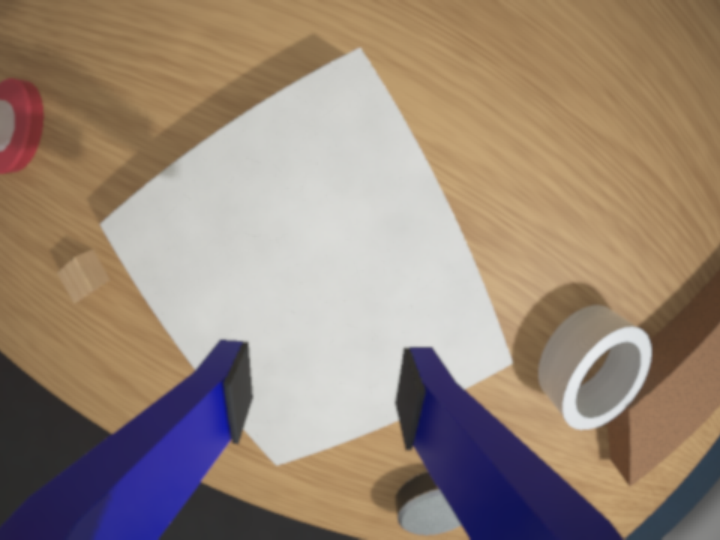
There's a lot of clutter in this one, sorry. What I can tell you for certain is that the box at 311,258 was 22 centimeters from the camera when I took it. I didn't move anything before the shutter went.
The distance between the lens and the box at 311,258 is 22 centimeters.
